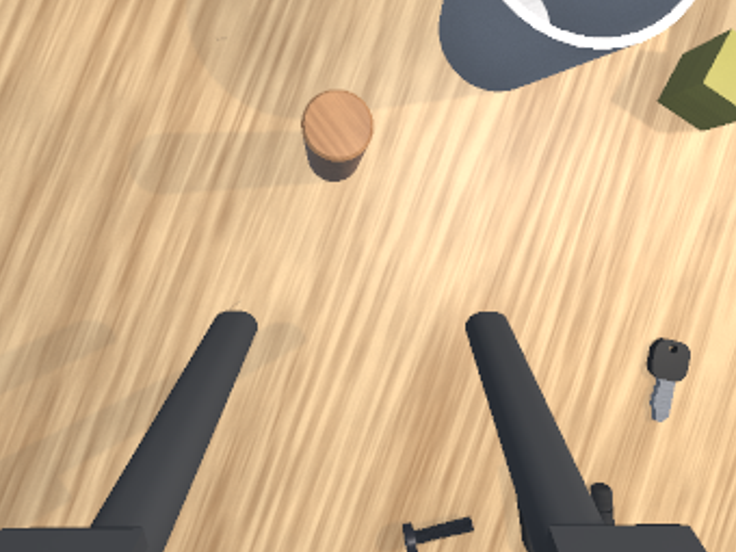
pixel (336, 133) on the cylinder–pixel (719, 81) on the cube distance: 16 centimetres
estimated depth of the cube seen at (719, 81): 18 centimetres
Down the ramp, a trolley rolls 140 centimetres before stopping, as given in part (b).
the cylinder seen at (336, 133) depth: 14 centimetres
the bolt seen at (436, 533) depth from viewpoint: 20 centimetres
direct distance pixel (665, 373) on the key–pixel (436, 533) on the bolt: 12 centimetres
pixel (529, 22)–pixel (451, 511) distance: 19 centimetres
